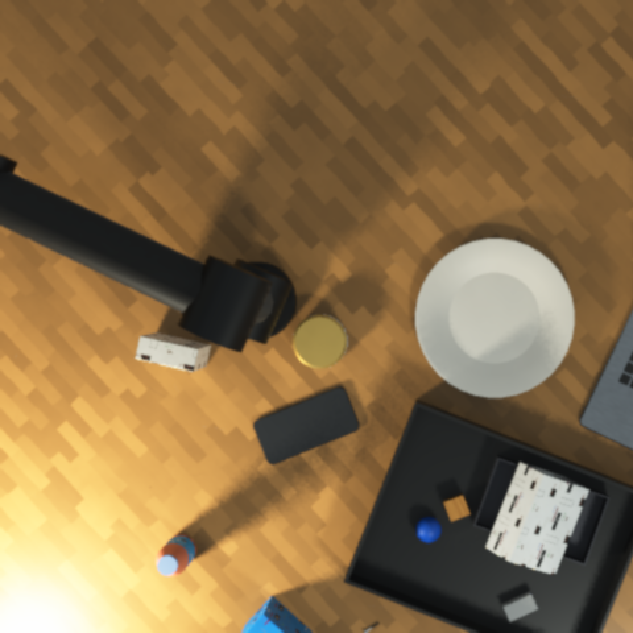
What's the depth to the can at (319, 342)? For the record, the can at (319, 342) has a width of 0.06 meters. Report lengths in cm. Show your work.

Actual span = 6.0 cm (as stated)
Endpoints: (301, 360), (339, 322)
Span in the image = √((339 - 301)² + (360 - 322)²) = 54 px
Focal length ≈ 1760 px
Depth = focal length · actual span / span in the image = 1760 · 6.0 / 54 = 195.6 cm
